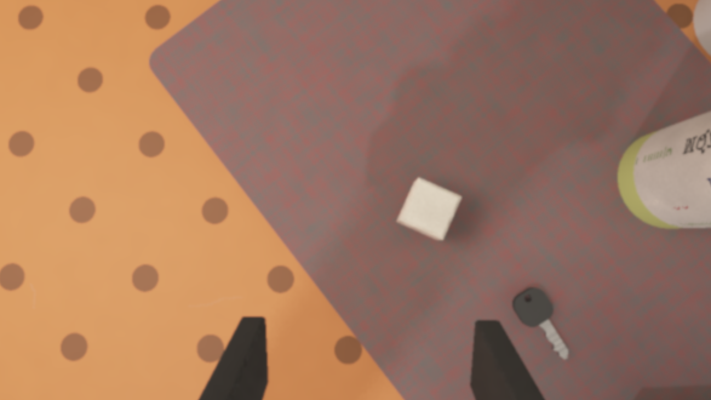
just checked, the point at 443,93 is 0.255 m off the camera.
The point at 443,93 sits 0.255 m from the camera.
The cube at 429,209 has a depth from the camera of 0.226 m.
